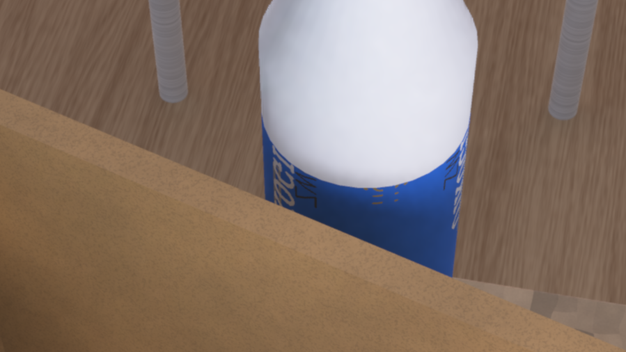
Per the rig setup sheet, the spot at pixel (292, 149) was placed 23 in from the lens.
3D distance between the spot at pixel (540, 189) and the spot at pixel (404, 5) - 41 in.
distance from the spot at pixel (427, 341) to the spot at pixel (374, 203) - 3 in.
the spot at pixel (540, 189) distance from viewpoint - 61 in.
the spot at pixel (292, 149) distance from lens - 23 in.
